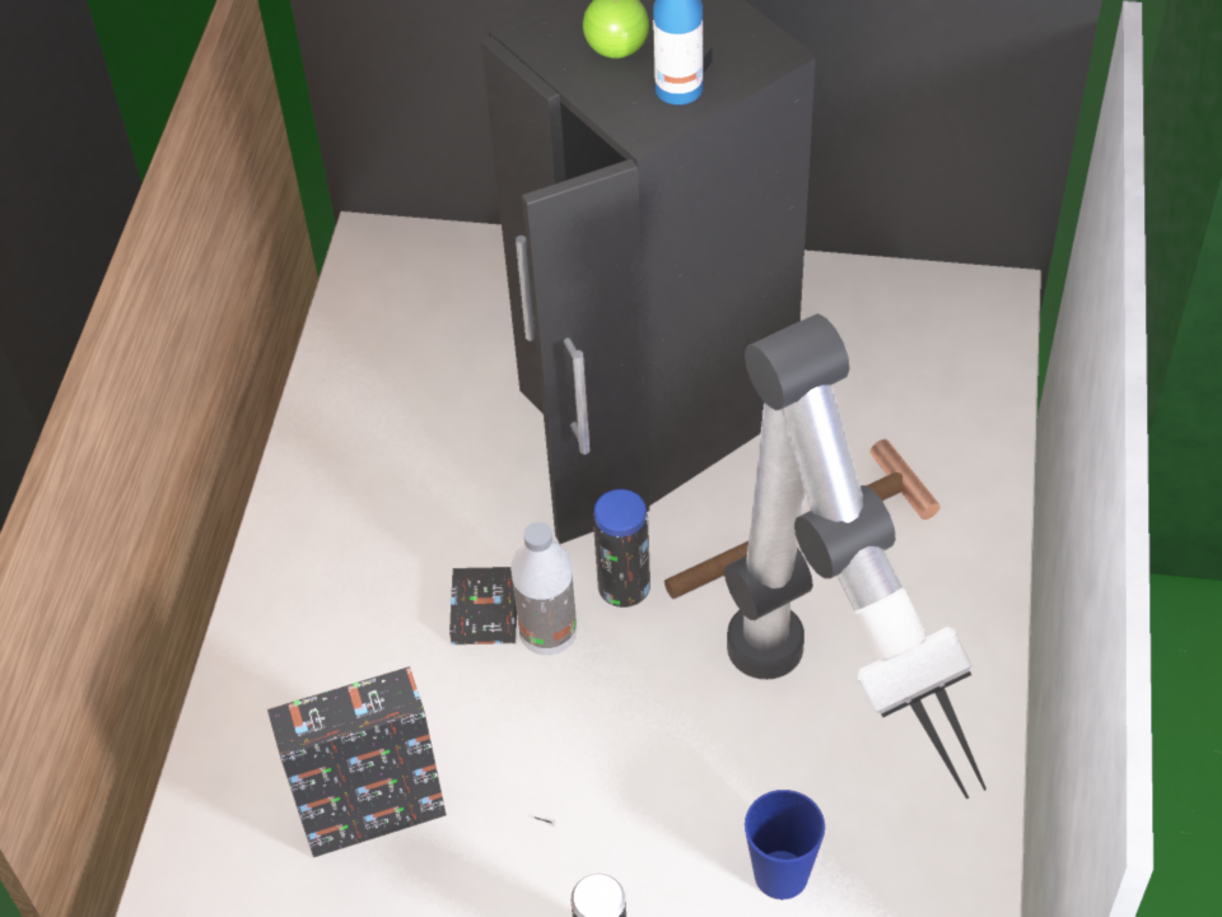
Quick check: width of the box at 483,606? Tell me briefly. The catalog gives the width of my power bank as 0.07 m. Around 0.07 m, I'd say.
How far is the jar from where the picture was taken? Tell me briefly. Looks like 2.22 m.
